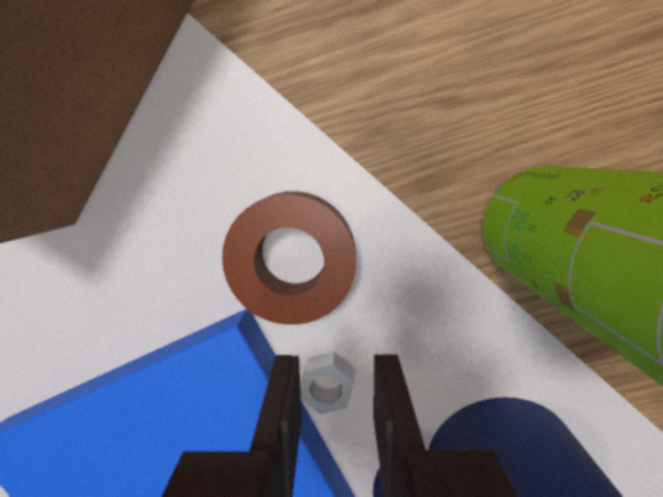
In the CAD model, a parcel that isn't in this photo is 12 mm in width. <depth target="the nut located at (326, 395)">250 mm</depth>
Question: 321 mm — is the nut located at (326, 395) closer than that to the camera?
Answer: Yes.

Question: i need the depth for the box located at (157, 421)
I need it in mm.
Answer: Around 235 mm.

